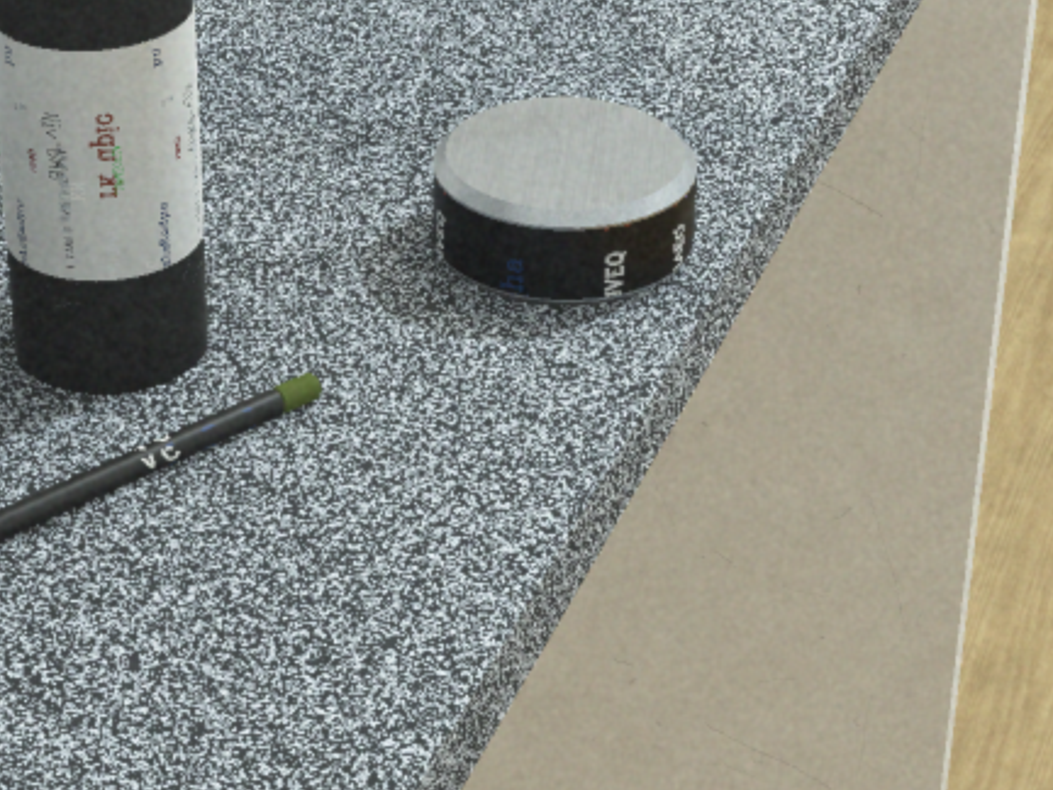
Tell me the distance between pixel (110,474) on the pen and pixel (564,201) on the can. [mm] ~175 millimeters
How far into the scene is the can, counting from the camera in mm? About 925 millimeters from the camera.
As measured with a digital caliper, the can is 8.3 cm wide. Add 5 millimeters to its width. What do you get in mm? Going by the figure you gave, it's 88 millimeters.
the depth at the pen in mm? 844 millimeters from the camera.
